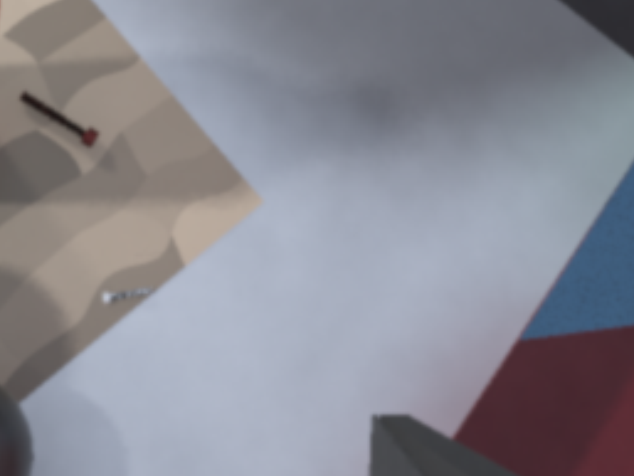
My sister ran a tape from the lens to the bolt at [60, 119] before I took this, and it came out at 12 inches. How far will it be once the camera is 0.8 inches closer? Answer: 11.2 inches
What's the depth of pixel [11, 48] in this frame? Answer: 12.1 inches
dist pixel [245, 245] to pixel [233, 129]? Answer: 1.8 inches
